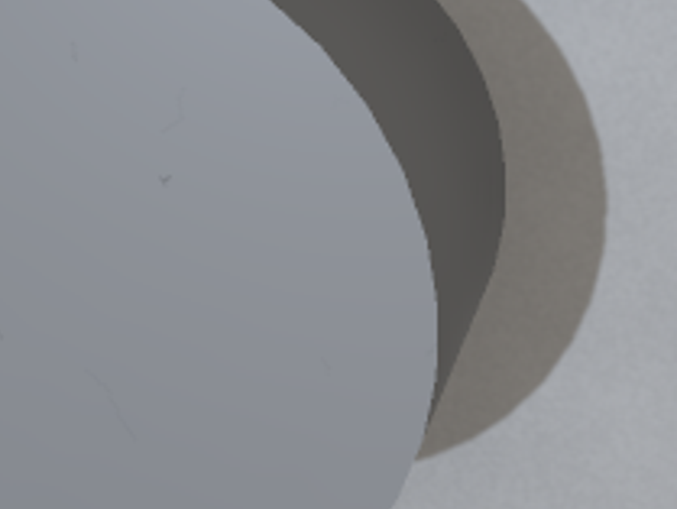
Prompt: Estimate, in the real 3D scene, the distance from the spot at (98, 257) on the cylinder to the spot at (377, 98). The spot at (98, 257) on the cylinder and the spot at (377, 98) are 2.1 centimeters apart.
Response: 2.1 centimeters

